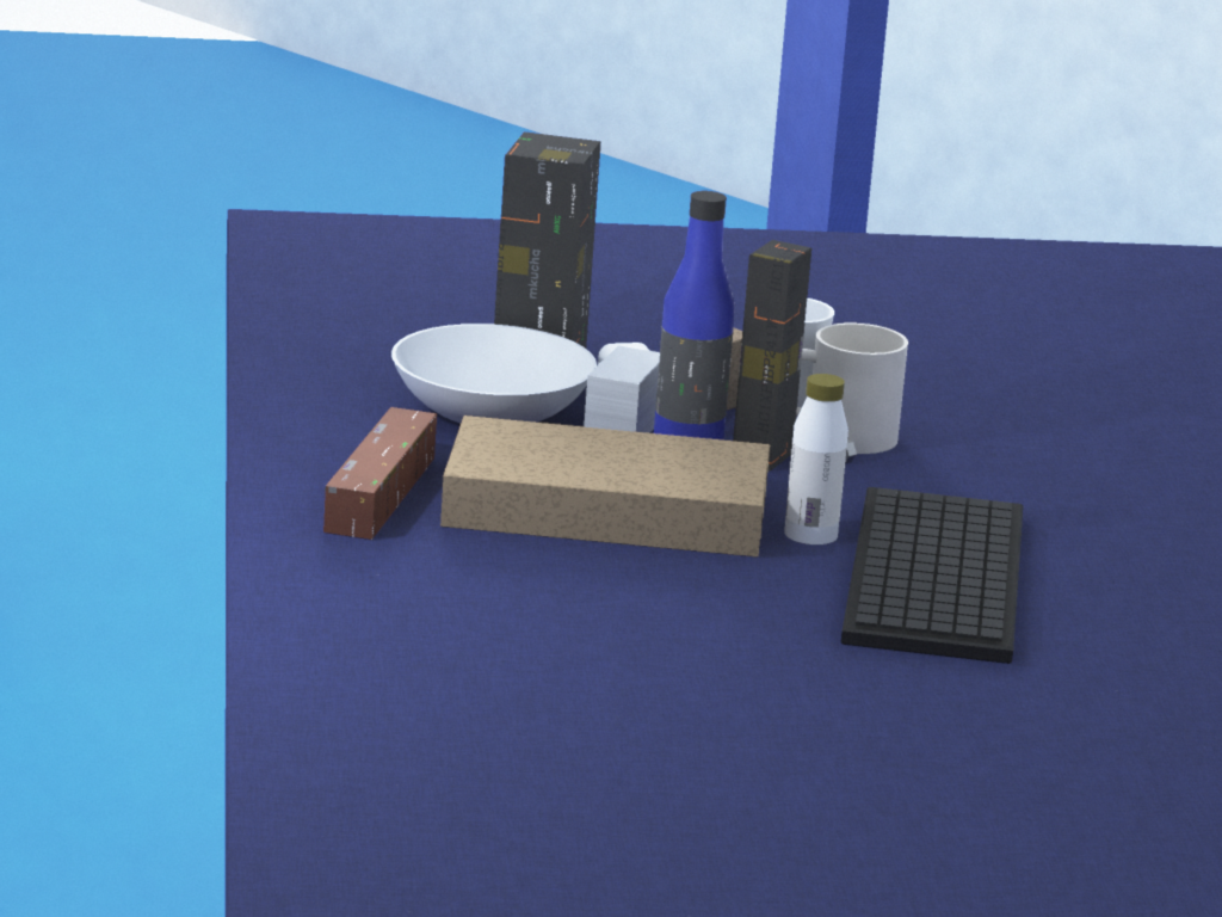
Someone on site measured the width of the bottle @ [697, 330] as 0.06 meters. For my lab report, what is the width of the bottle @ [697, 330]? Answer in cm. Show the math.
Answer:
True span = 6.0 cm (your figure)
Answer: 6.0 cm
